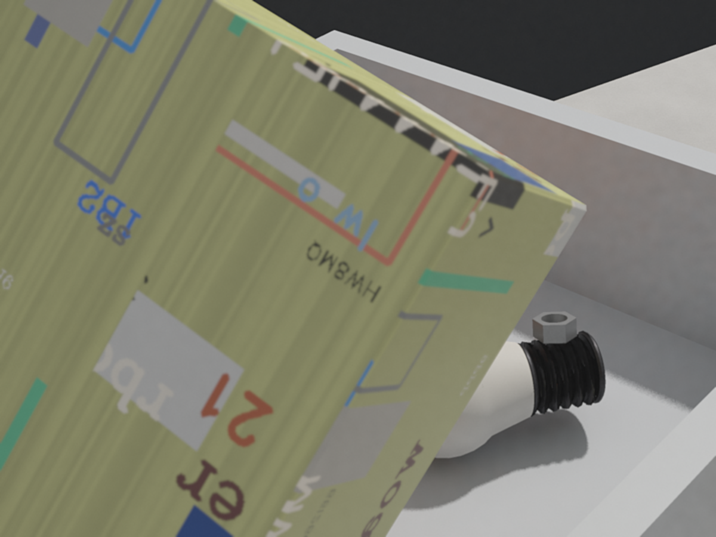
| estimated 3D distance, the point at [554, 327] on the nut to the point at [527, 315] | 3 inches |
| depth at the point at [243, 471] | 8.3 inches |
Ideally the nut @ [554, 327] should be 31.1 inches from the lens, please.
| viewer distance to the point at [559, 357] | 17.9 inches |
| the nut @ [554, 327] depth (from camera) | 17.9 inches |
